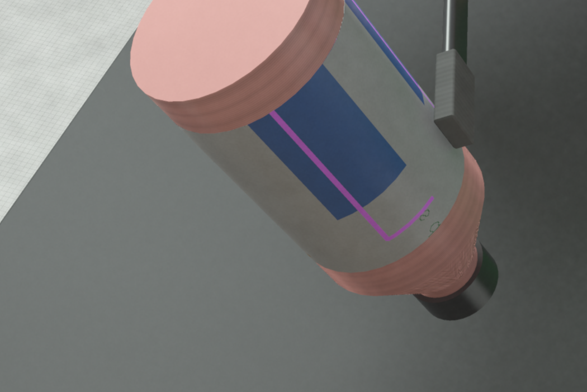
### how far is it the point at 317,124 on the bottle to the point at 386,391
About 0.247 m

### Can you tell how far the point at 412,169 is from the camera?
About 0.375 m

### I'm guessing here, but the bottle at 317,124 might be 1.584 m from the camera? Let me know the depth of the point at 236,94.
About 0.334 m

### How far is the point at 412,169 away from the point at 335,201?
About 0.026 m

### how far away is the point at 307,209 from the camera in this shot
About 0.372 m

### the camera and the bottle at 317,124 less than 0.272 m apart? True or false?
False

